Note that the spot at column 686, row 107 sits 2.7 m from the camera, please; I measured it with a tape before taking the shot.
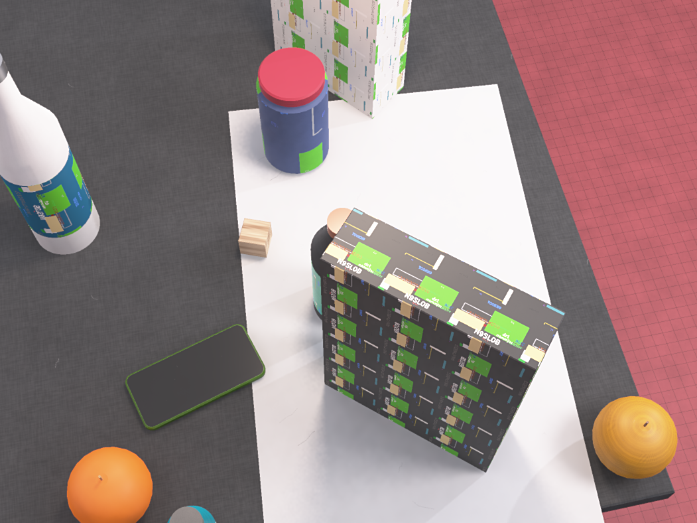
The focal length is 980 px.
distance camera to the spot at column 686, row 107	2.7 m.
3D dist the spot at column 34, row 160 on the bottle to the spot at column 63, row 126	0.317 m.
